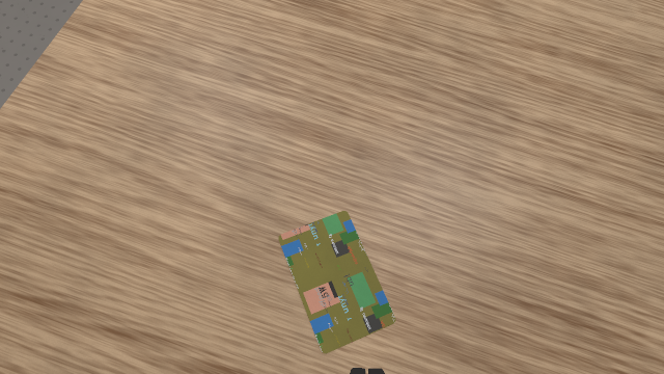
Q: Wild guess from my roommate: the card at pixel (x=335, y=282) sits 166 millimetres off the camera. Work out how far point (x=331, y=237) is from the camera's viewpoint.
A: Roughly 315 millimetres.
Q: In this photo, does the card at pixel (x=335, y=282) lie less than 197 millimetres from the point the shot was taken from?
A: No.
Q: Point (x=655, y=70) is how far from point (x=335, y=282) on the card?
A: Roughly 343 millimetres.
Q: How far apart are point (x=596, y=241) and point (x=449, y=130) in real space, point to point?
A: Roughly 135 millimetres.
